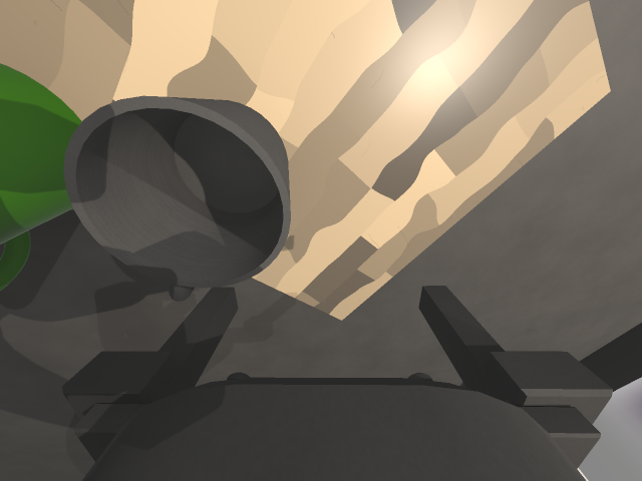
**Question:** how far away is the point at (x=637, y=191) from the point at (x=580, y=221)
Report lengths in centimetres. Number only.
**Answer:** 5.2

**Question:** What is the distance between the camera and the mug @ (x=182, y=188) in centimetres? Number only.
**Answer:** 14.3

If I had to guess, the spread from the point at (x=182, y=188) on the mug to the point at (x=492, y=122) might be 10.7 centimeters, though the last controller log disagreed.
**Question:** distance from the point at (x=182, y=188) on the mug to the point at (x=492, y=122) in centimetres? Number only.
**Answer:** 22

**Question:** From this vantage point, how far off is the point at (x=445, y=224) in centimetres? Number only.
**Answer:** 20.1

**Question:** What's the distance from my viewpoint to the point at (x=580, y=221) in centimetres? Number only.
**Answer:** 22.4

